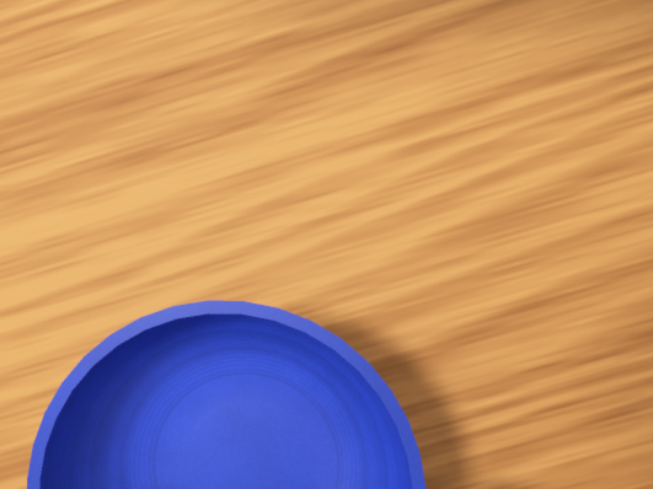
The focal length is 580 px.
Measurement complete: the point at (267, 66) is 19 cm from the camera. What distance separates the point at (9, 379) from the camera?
20 cm
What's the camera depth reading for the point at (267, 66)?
19 cm
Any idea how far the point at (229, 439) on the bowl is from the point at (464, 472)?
8 cm
